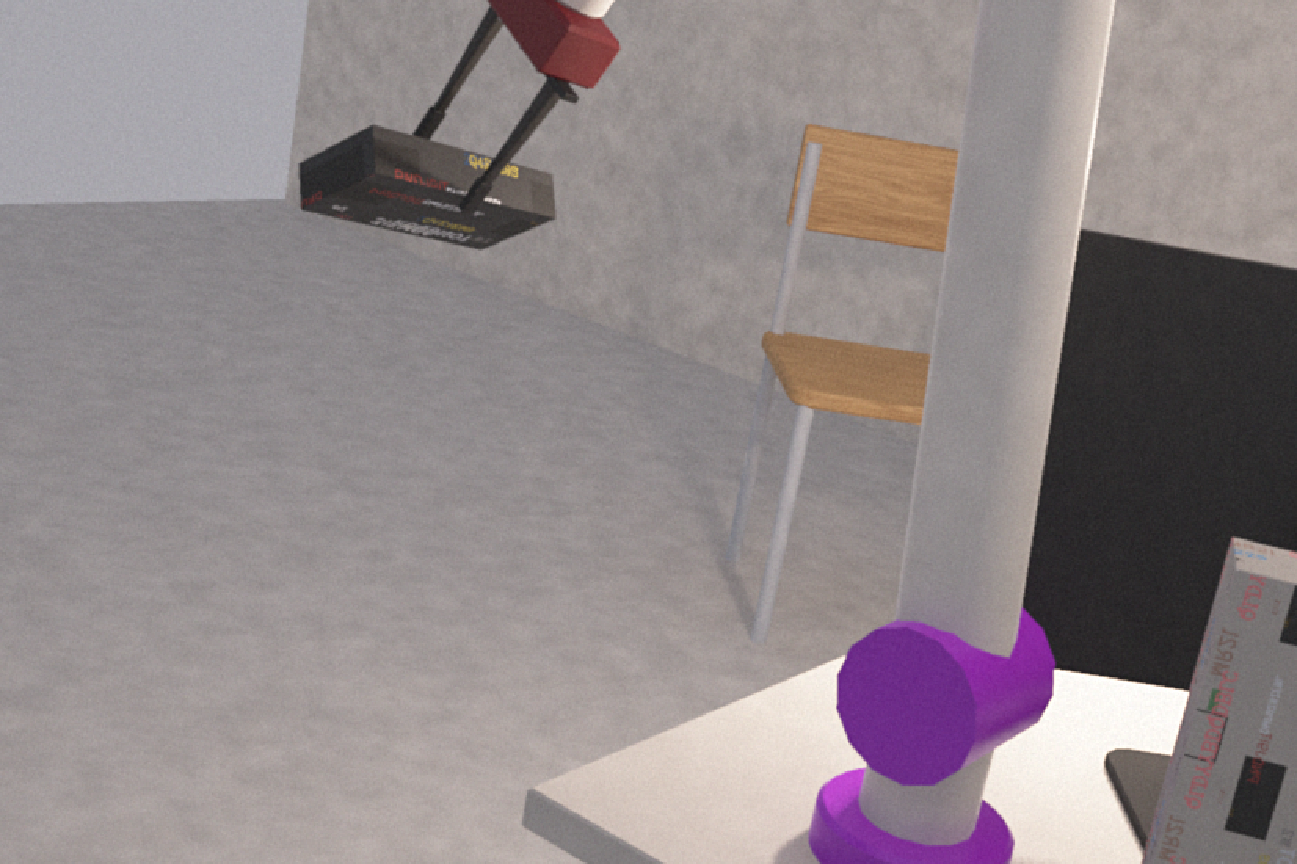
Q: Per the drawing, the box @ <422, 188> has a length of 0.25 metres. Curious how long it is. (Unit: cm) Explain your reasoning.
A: Actual size = 25.0 cm (from the question)
There's nothing to calculate: the length is 25.0 cm.
